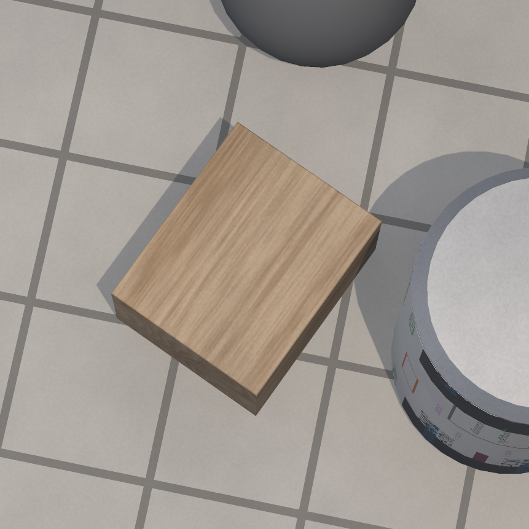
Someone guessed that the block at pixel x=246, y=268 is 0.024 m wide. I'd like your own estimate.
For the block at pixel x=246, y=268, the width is 0.062 m.
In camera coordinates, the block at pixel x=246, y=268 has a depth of 0.801 m.
